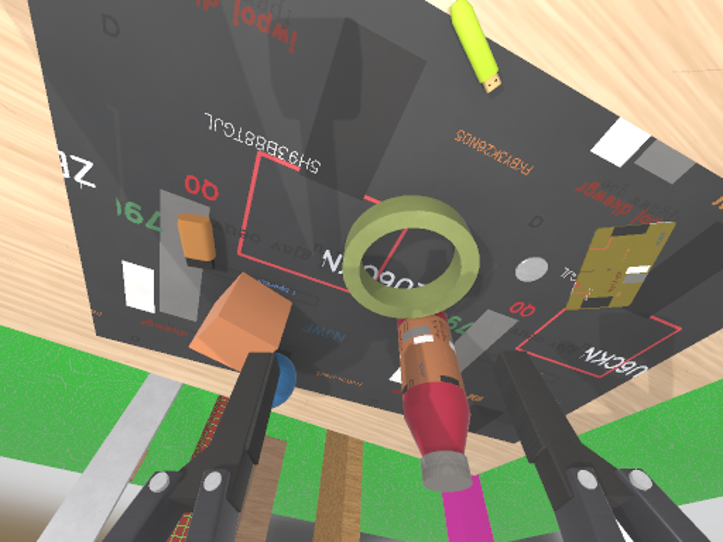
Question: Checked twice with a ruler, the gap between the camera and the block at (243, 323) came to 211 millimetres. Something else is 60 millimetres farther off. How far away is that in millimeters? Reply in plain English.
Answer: That would be 271 millimetres.

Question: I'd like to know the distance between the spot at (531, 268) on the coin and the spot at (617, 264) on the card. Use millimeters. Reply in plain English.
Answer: It comes to 61 millimetres.

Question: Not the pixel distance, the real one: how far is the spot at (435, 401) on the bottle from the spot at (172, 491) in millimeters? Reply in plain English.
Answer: Straight line: 144 millimetres.

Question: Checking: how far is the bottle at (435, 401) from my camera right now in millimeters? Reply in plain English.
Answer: The depth is 183 millimetres.

